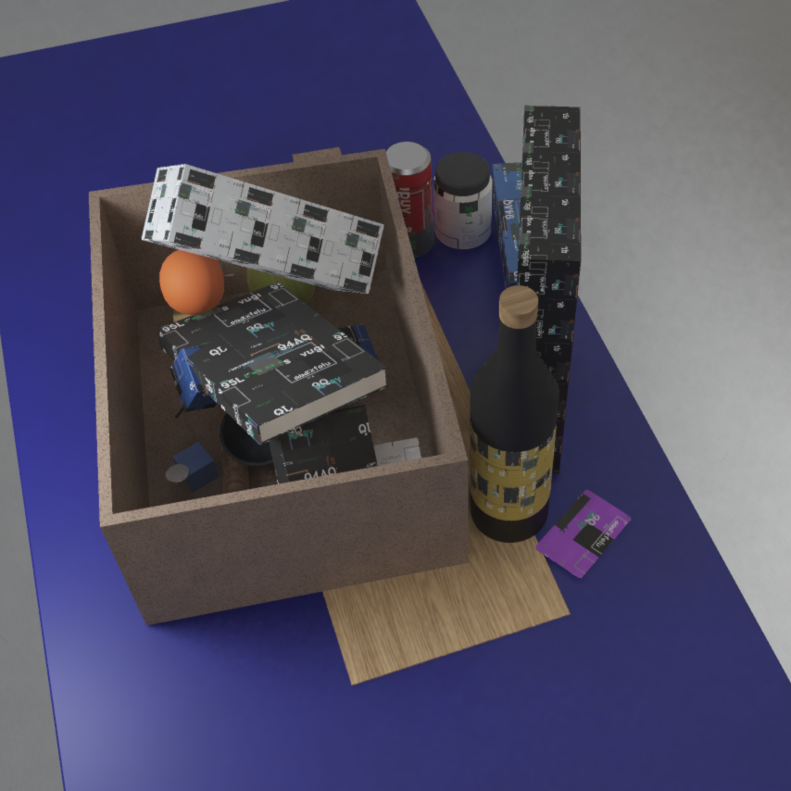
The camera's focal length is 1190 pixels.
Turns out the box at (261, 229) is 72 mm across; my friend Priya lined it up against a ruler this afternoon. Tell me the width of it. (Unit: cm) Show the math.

Actual size ≈ 7.2 cm, as given
There's nothing to calculate: the width is 7.2 cm.
